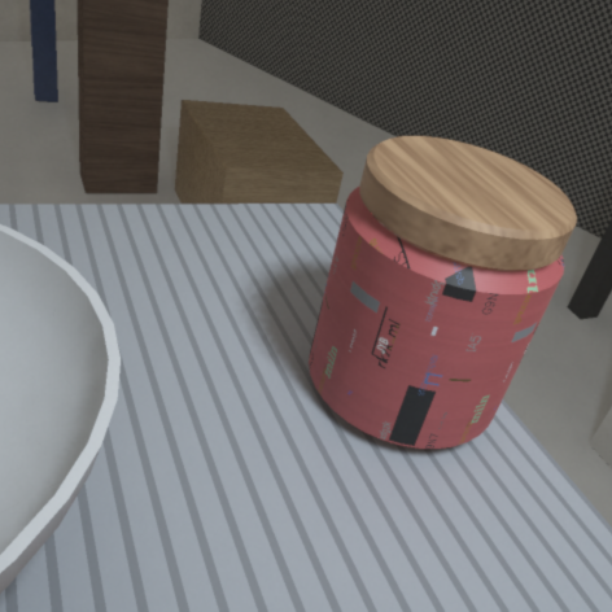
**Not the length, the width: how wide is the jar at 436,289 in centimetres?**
~7.5 cm

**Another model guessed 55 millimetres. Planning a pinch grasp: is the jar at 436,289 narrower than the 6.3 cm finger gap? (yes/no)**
no

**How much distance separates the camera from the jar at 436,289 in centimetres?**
~19.3 cm

